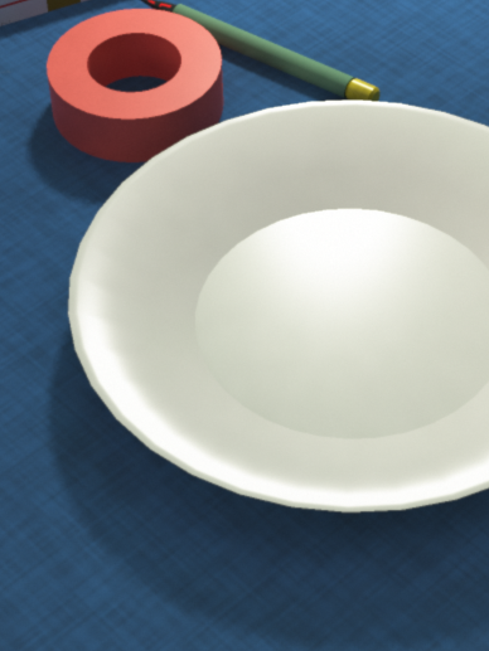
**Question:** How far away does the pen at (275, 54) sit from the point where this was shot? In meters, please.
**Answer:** 0.611 meters from the camera.

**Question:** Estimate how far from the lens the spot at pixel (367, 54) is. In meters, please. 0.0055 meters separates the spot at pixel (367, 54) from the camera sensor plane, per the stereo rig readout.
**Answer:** I think there's been a mix-up: it looks like 0.621 meters, not 0.0055 meters.

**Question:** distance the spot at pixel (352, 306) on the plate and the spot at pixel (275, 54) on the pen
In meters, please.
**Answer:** Roughly 0.121 meters.

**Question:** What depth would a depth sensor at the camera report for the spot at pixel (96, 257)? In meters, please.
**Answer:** The depth is 0.53 meters.

